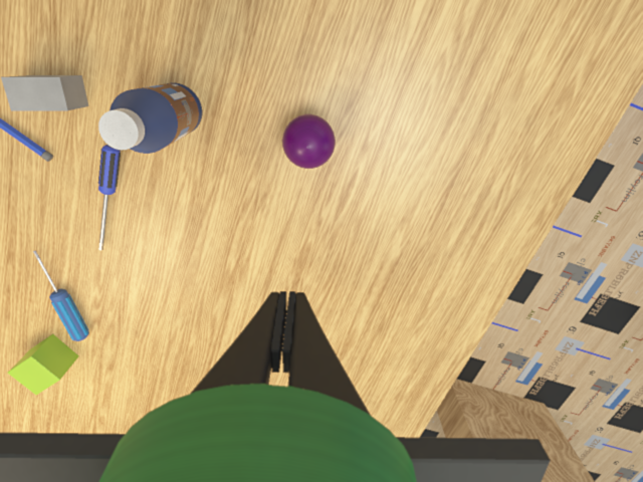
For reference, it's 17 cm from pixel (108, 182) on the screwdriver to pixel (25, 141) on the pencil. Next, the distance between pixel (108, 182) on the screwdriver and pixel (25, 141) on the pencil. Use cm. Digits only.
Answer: 17
